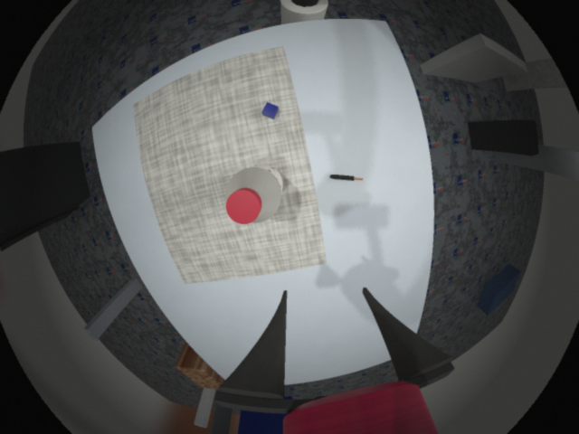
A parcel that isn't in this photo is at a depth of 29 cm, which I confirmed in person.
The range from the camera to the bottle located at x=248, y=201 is 15.6 cm.
